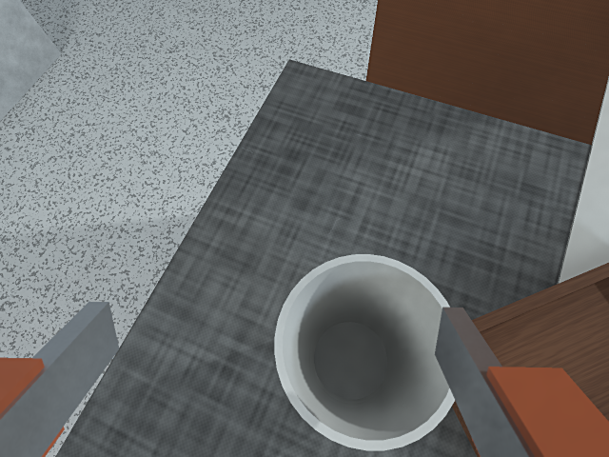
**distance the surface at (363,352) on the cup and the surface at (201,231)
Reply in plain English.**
132 mm

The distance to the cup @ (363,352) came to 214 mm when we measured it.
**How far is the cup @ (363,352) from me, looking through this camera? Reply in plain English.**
From what you told me, 214 mm.

